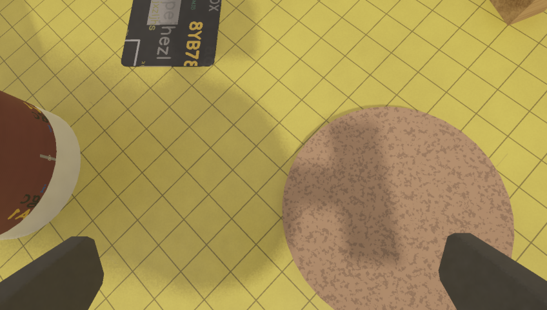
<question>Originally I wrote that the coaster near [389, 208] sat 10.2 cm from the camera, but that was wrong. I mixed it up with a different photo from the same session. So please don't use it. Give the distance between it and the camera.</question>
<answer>12.2 cm</answer>
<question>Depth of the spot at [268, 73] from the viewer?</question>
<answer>14.7 cm</answer>
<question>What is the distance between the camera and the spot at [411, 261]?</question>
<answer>11.6 cm</answer>
